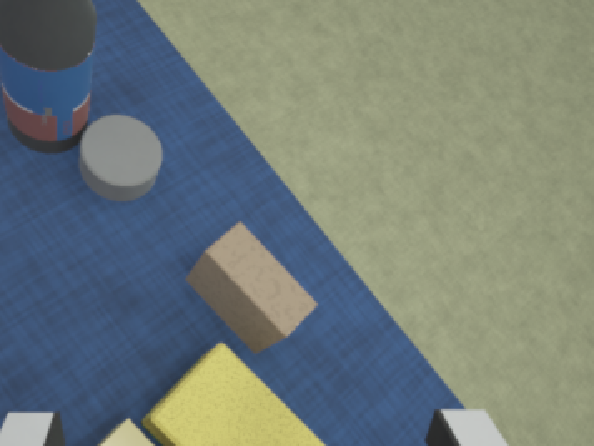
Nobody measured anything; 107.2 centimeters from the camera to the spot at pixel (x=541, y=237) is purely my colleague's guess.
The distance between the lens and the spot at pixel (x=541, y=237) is 187.4 centimeters.
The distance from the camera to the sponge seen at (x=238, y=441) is 26.2 centimeters.
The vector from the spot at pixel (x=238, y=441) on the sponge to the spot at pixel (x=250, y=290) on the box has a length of 8.2 centimeters.
